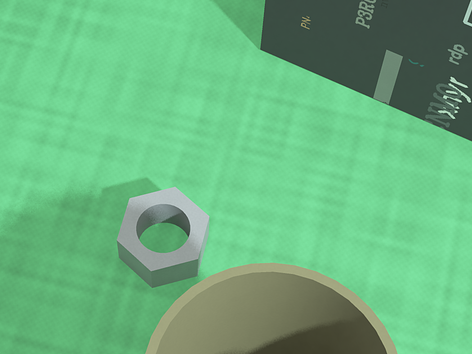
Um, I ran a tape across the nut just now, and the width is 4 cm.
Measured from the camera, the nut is 50 cm away.
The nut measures 4 cm across.
